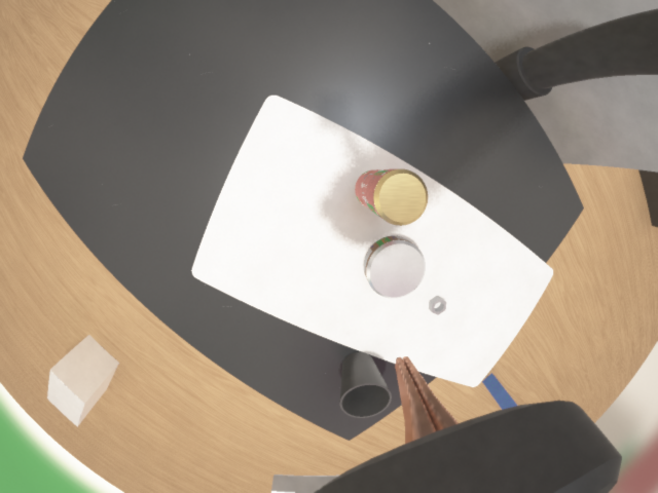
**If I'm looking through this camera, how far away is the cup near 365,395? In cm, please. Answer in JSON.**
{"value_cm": 40.8}

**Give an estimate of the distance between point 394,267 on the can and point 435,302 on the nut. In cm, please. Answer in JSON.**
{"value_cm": 10.6}

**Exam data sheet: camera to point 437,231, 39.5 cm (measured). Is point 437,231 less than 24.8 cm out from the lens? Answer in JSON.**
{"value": false}

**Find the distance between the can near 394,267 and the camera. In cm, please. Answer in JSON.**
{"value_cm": 36.9}

